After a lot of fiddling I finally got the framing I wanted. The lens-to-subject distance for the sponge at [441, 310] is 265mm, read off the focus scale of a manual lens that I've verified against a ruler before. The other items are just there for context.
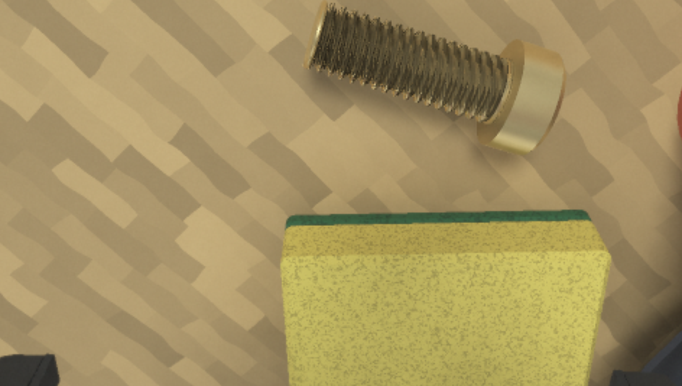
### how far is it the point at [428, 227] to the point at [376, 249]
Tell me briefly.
I get 23mm.

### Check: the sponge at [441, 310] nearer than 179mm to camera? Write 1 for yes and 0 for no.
0

